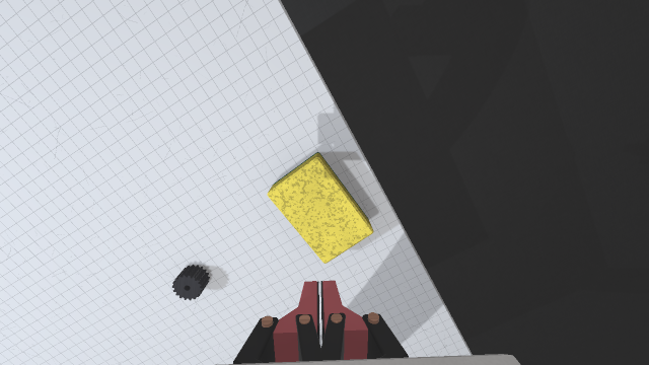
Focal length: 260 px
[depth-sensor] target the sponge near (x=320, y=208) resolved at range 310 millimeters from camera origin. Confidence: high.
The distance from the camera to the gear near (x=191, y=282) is 352 millimeters.
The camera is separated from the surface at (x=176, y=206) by 349 millimeters.
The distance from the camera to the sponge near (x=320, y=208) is 310 millimeters.
